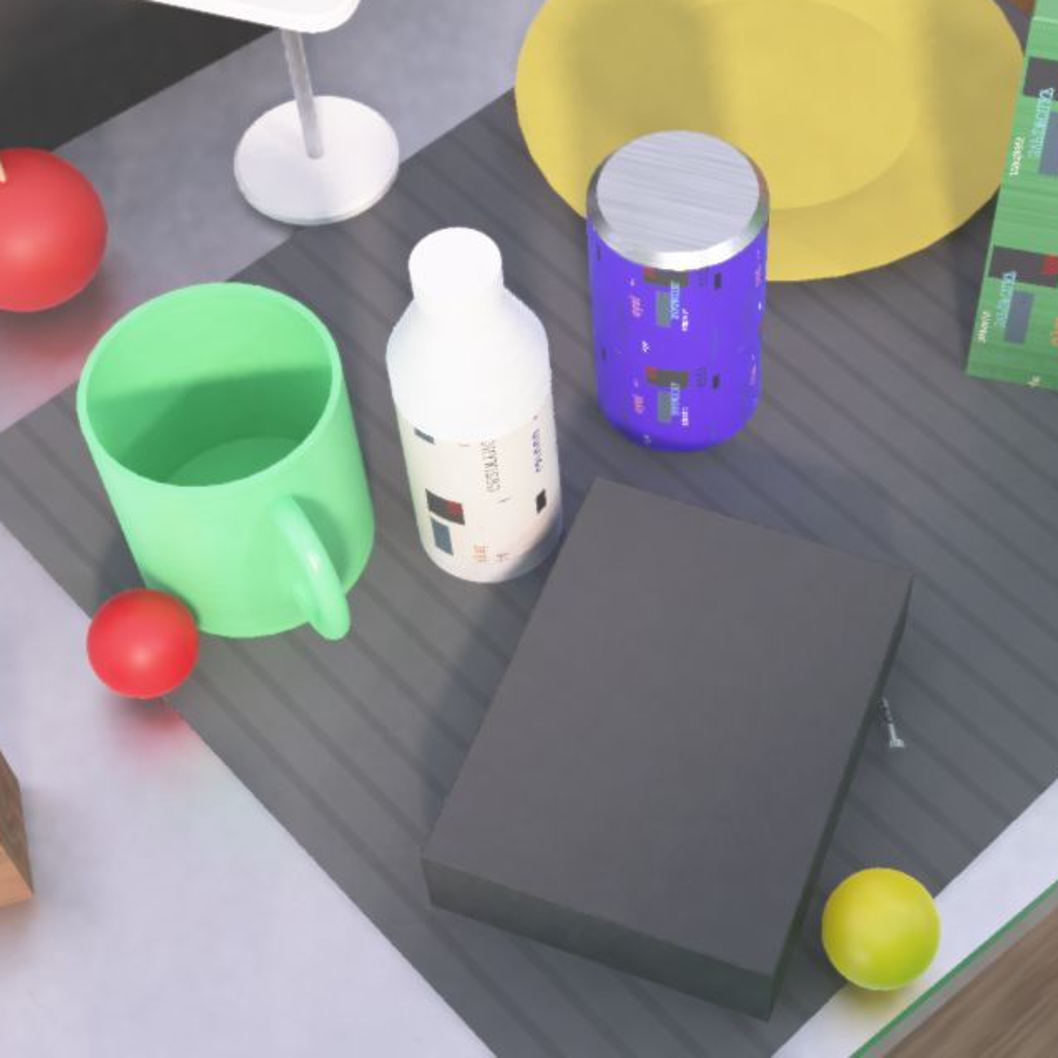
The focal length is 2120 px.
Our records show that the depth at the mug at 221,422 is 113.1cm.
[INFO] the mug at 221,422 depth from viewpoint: 113.1cm
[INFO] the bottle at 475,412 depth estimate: 98cm
